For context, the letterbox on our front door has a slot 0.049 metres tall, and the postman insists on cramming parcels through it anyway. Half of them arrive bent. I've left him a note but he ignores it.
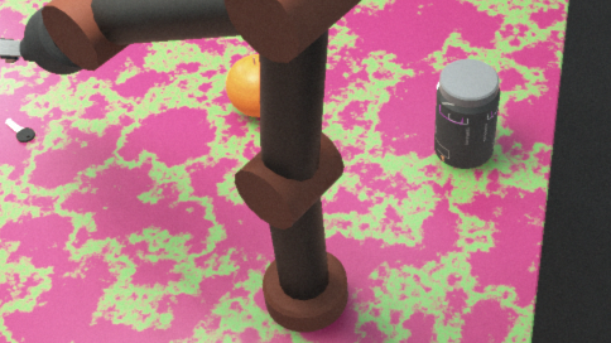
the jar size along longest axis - 0.125 metres
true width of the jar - 0.068 metres
